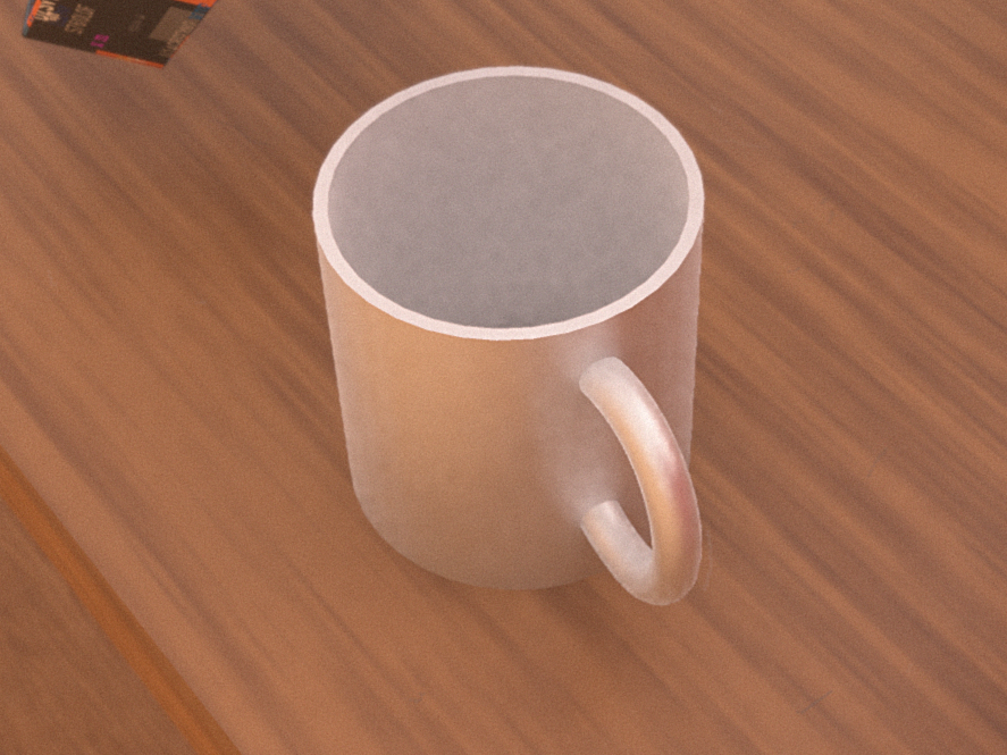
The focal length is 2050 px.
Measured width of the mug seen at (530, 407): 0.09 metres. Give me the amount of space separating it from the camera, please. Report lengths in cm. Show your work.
Real size ~ 9.0 cm (your figure)
Endpoints: (331, 334), (696, 336)
Size in the image = sqrt((696 - 331)**2 + (336 - 334)**2) = 365 px
Distance = focal length * real size / size in the image = 2050 * 9.0 / 365 = 50.5 cm
